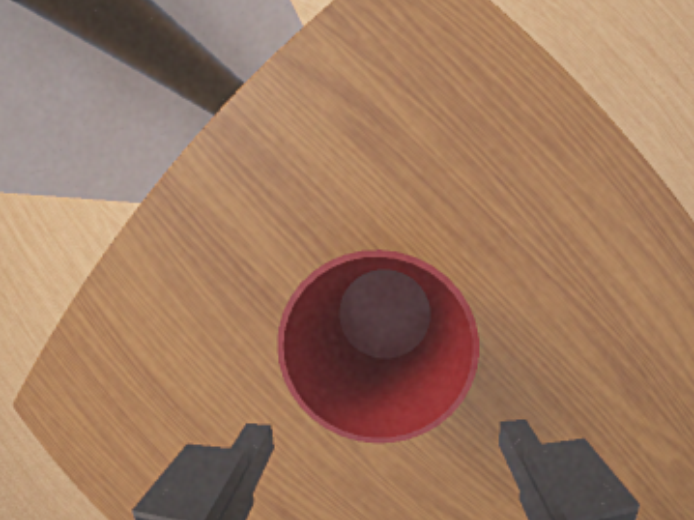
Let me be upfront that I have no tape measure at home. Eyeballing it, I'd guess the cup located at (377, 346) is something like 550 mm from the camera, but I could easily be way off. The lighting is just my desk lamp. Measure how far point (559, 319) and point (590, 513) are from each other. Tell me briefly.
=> Around 210 mm, point to point.
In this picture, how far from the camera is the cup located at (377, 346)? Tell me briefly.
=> Depth: 282 mm.
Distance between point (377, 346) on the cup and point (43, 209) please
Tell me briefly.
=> Estimated: 1289 mm.
